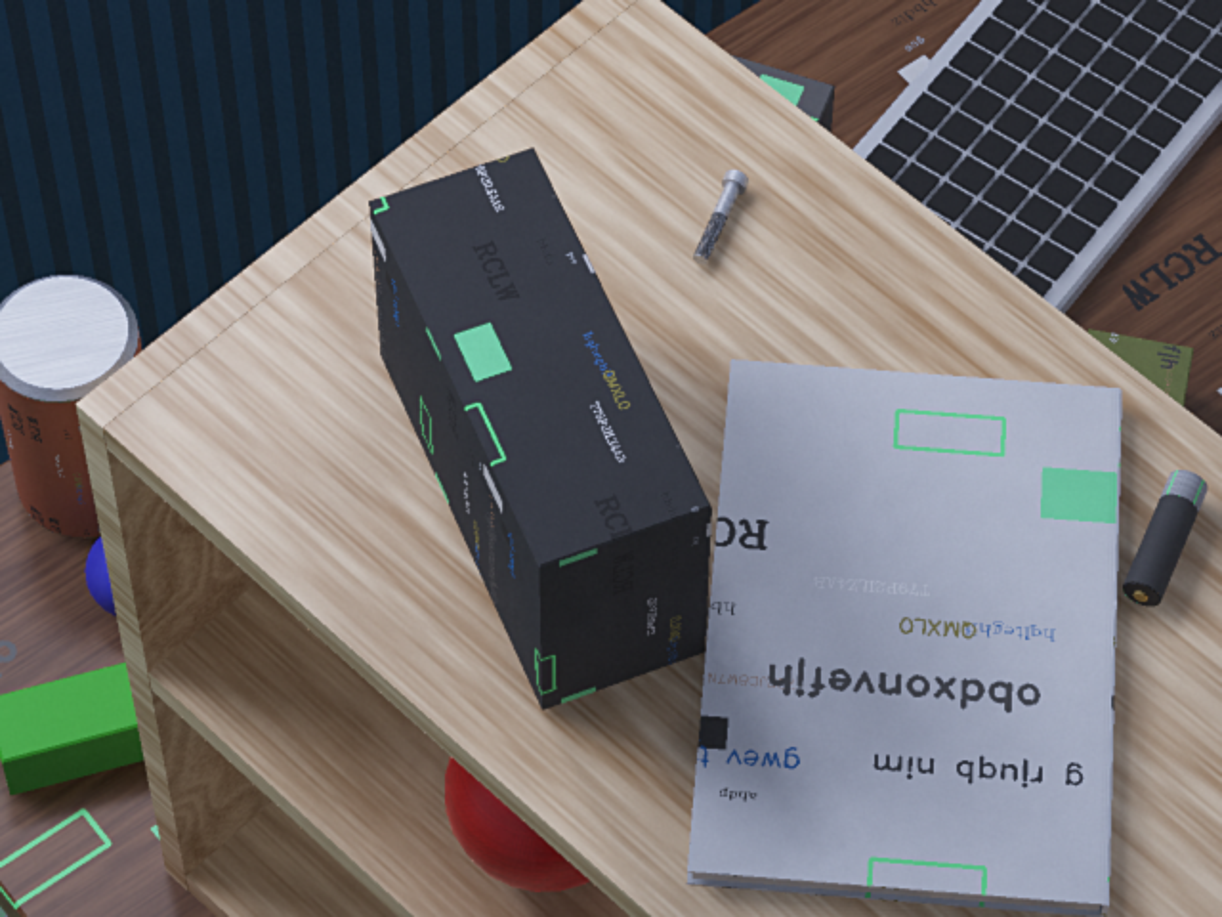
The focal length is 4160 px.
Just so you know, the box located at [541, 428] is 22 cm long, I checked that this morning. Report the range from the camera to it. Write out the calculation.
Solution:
Actual span ≈ 22.0 cm (given)
Edge pixels: (431, 181), (654, 669)
Span in the image = √((654 - 431)² + (669 - 181)²) = 537 px
Depth = focal length · actual span / span in the image = 4160 · 22.0 / 537 = 170.4 cm
